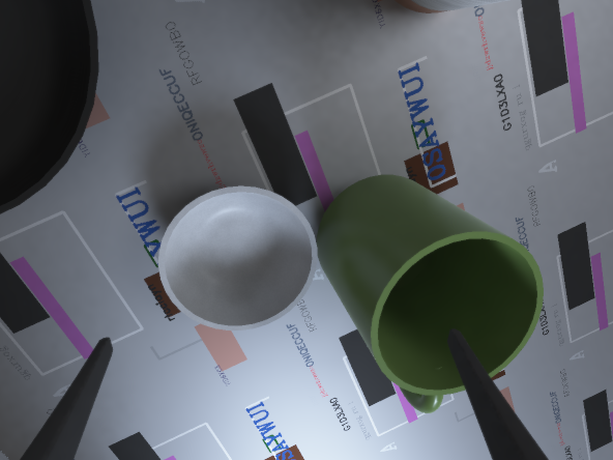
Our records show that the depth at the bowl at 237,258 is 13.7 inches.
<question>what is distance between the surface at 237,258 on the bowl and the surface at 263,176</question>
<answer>2.6 inches</answer>
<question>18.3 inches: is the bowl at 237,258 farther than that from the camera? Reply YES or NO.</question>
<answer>NO</answer>
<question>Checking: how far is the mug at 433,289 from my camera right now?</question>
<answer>14.4 inches</answer>
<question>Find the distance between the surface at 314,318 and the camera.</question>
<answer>15.3 inches</answer>
